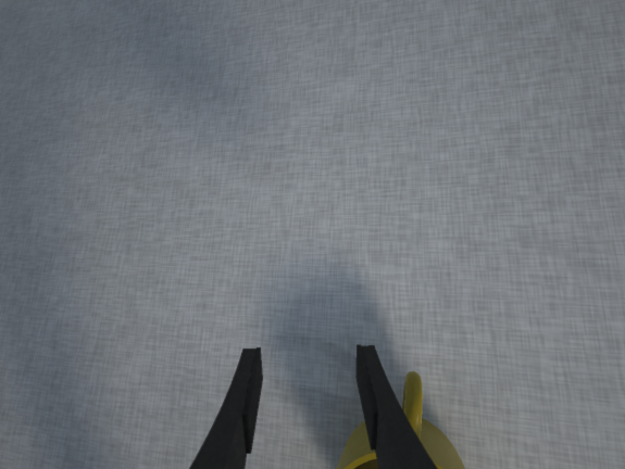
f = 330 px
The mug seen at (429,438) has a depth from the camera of 9 inches.
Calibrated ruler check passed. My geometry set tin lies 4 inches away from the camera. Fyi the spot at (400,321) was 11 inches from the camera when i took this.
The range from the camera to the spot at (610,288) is 10 inches.
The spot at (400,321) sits 11 inches from the camera.
